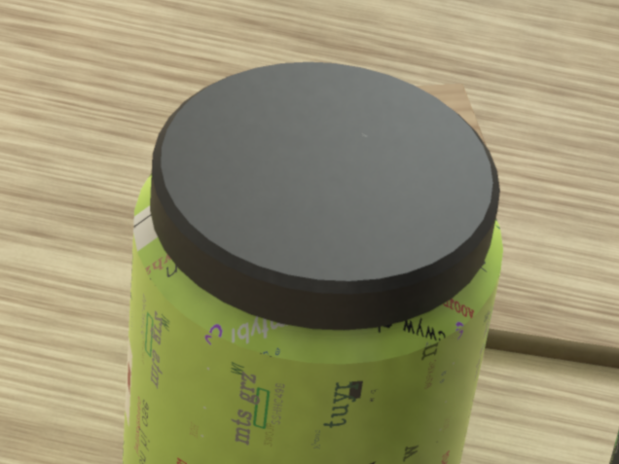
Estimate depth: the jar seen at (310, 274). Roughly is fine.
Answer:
~45cm
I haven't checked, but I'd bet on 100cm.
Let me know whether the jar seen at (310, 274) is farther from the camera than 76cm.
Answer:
no
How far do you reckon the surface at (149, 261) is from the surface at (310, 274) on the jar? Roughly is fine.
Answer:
~4cm
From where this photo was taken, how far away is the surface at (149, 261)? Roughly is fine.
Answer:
~48cm
